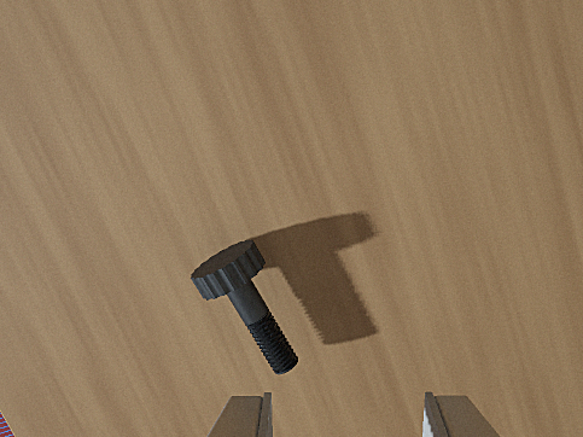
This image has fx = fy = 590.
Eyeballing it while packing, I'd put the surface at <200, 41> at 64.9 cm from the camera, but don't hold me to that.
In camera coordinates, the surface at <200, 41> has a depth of 18.9 cm.
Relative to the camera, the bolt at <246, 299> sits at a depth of 19.5 cm.
